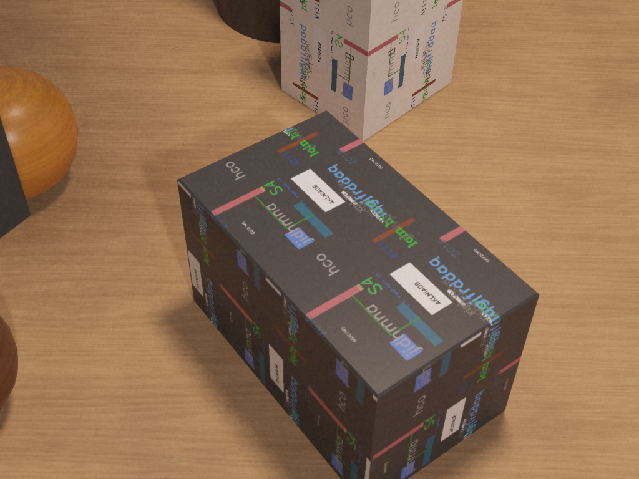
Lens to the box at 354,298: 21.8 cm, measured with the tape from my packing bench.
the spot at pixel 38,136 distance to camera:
28.9 cm.
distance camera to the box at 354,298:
21.8 cm.
